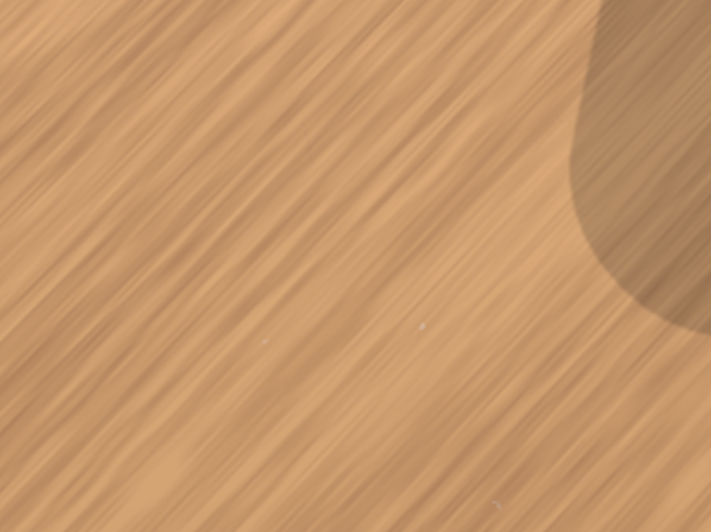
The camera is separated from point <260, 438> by 339 millimeters.
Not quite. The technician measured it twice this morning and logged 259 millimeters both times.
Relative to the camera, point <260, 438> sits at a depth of 259 millimeters.
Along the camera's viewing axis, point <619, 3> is 280 millimeters out.
